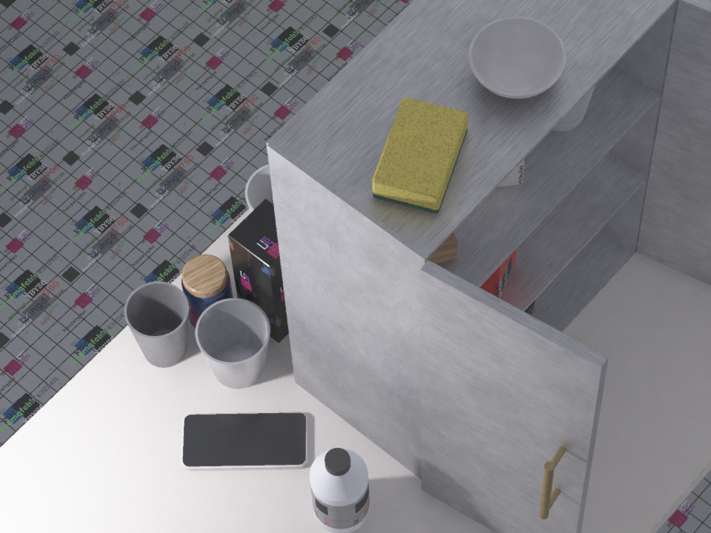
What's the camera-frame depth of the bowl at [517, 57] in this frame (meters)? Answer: roughly 2.27 meters
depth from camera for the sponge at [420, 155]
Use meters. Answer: roughly 2.18 meters
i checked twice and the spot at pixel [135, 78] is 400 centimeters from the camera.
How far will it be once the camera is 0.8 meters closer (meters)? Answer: 3.2 meters
